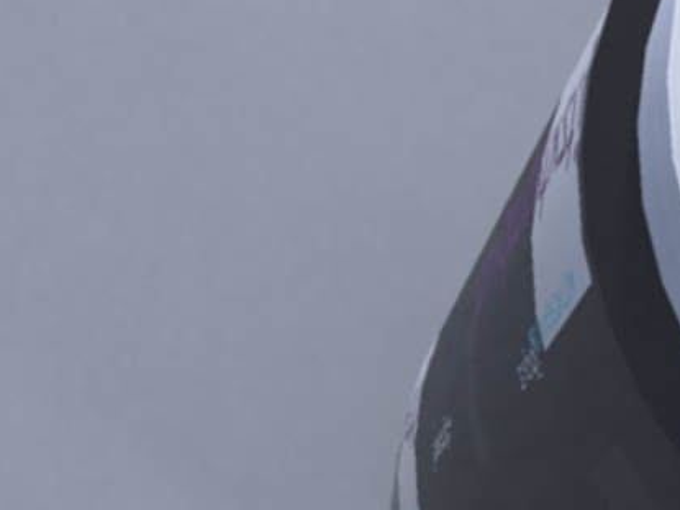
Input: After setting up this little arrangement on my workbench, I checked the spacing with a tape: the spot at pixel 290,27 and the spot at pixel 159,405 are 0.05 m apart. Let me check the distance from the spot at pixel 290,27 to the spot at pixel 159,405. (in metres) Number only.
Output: 0.05
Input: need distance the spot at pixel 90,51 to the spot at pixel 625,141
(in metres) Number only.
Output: 0.15
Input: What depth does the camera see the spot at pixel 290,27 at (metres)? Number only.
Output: 0.36
